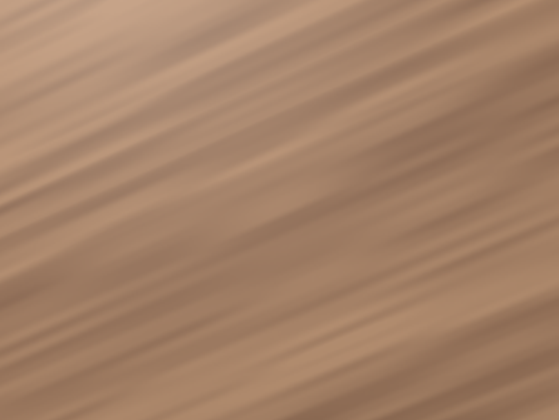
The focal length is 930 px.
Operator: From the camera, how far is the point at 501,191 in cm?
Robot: 16.9 cm
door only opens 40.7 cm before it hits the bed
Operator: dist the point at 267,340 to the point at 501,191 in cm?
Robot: 5.2 cm
